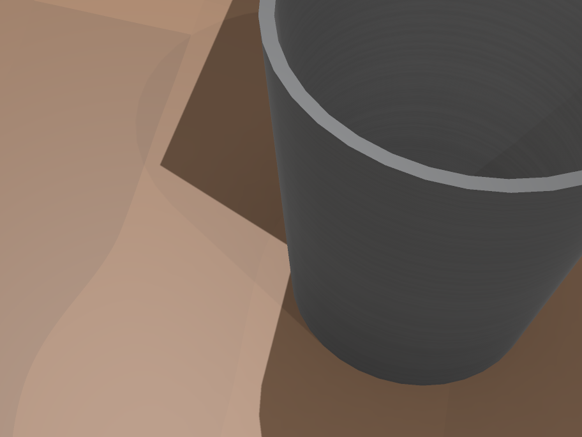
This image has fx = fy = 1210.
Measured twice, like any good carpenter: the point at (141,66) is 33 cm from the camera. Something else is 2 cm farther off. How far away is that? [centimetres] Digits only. 35
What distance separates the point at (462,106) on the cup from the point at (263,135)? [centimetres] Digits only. 5.8
